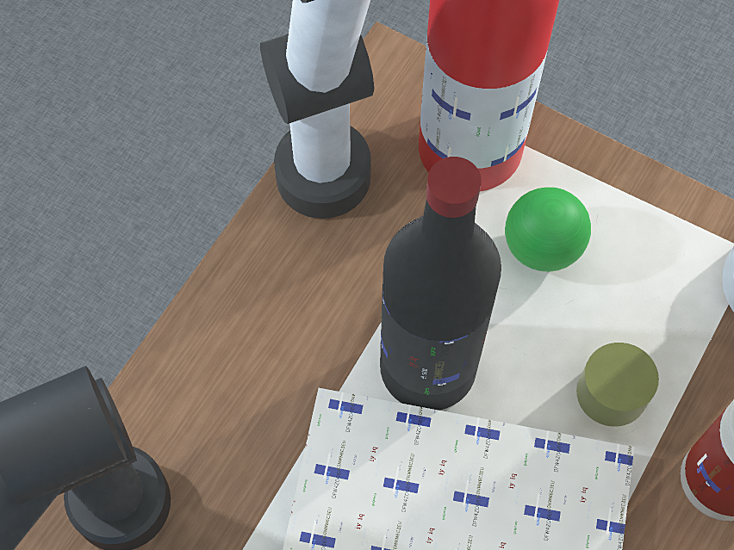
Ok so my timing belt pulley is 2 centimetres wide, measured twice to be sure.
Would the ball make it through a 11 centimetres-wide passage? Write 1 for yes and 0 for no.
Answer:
1
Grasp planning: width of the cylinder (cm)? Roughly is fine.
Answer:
5 centimetres
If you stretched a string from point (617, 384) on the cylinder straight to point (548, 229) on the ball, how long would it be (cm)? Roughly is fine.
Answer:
Somewhere around 13 centimetres.
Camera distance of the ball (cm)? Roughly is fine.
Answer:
That's 93 centimetres.
